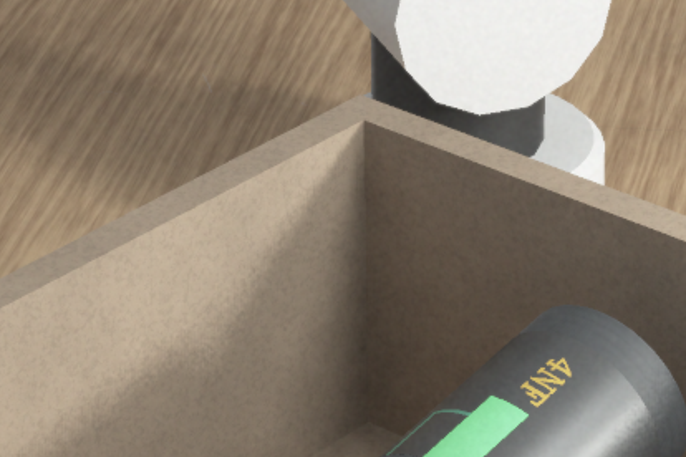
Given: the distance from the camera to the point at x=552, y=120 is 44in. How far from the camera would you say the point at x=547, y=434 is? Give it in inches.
34in
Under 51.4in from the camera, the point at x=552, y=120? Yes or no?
yes
